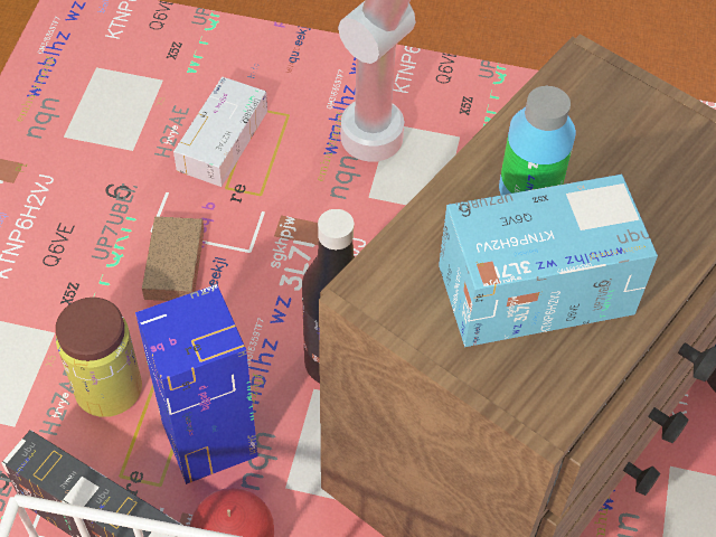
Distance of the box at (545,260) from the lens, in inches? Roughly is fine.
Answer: 32in
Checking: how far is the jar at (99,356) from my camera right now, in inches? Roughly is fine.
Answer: 43in
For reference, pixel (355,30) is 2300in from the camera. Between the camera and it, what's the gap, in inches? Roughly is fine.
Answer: I think there's been a mix-up: it looks like 48in, not 2300in.
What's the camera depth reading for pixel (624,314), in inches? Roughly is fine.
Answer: 35in
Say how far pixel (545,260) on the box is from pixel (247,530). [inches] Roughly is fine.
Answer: 16in
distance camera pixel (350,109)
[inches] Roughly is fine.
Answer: 54in
